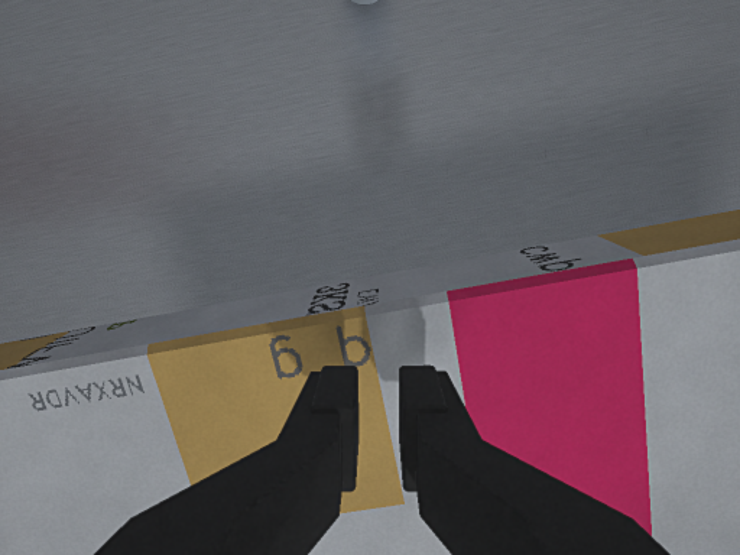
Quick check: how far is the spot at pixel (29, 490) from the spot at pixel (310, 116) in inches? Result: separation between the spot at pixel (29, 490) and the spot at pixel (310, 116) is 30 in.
30 in.
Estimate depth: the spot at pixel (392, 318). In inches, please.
4.2 in.
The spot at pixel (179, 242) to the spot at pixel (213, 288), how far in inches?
3.9 in.
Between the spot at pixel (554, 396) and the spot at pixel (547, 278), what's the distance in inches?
1.1 in.
